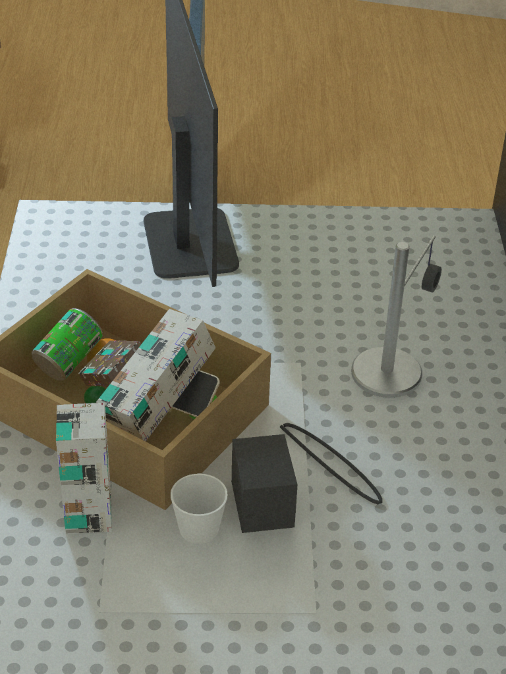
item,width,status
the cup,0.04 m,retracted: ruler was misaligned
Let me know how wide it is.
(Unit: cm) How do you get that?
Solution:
Depth ≈ 192.0 cm
Edges: (174, 508), (224, 508)
Apparent size = 224 - 174 = 50 px
Focal length ≈ 1270 px
Actual size = depth * apparent size / focal length = 192.0 * 50 / 1270 = 7.6 cm
